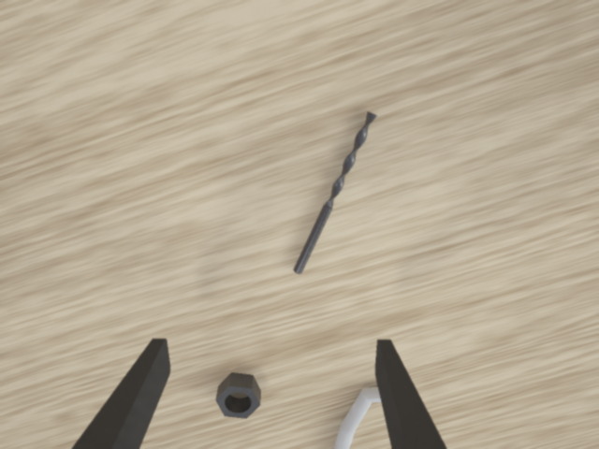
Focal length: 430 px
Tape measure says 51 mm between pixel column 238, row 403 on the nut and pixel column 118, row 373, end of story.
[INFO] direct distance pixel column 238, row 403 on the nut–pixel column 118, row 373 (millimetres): 51
